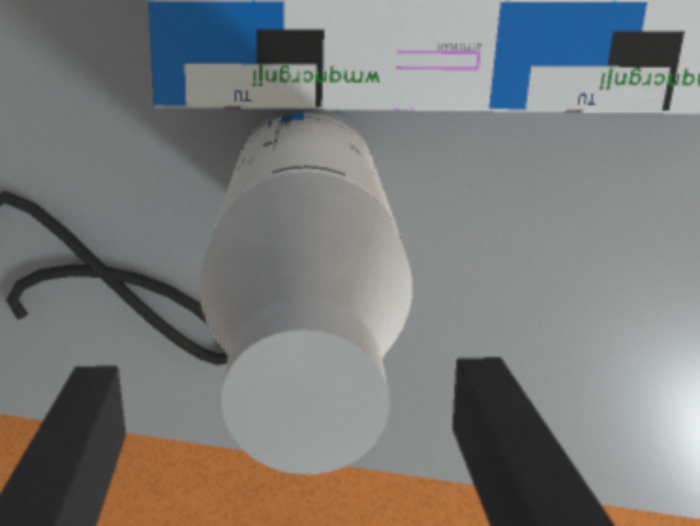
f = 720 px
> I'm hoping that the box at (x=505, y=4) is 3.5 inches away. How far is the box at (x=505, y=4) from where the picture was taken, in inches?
around 8.9 inches
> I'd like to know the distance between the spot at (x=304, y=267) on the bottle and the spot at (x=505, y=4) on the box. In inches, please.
around 5 inches
